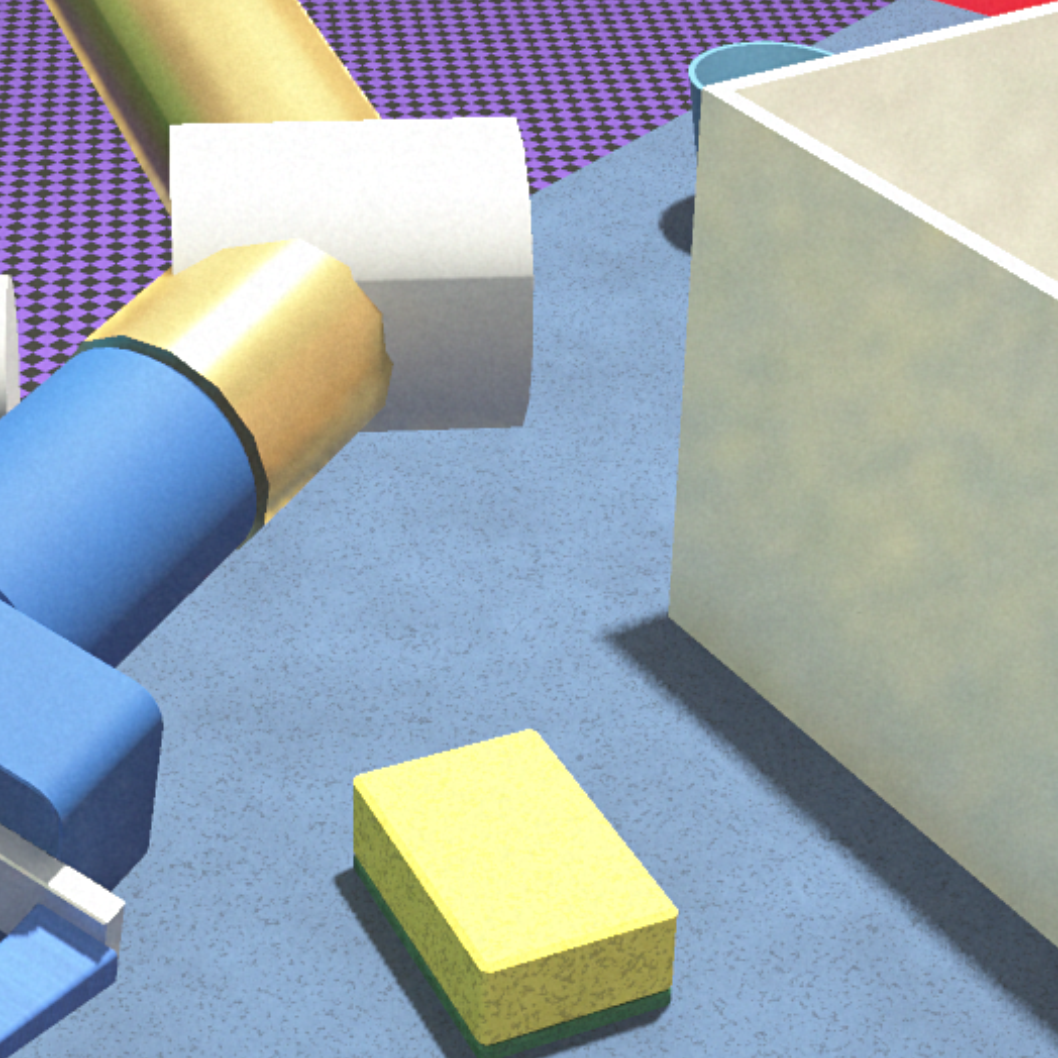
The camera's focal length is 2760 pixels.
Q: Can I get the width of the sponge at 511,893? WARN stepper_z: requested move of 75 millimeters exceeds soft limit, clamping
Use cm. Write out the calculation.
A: Depth ≈ 87.8 cm
Edge pixels: (411, 956), (610, 826)
Apparent size = sqrt((610 - 411)^2 + (956 - 826)^2) = 238 px
Actual size = depth * apparent size / focal length = 87.8 * 238 / 2760 = 7.6 cm
